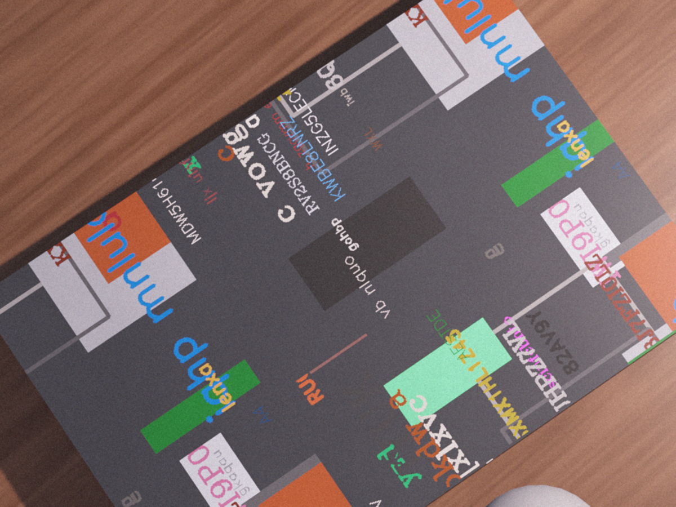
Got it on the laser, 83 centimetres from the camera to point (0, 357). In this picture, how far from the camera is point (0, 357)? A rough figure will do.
83 centimetres
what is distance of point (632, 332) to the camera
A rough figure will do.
80 centimetres
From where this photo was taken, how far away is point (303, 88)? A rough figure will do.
82 centimetres
